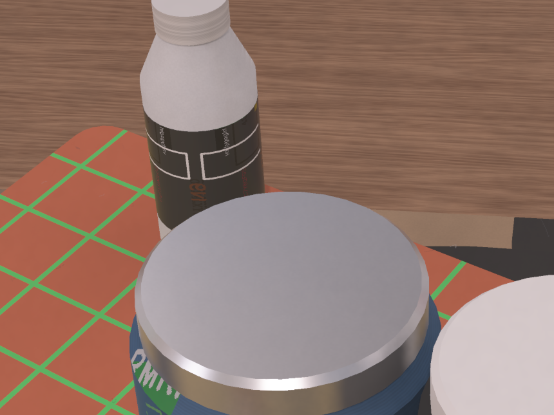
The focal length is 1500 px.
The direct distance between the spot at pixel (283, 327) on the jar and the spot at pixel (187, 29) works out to 8 inches.
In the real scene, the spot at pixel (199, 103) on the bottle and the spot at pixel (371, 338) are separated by 8 inches, point to point.
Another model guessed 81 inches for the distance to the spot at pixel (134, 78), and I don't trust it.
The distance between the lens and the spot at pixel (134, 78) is 85 inches.
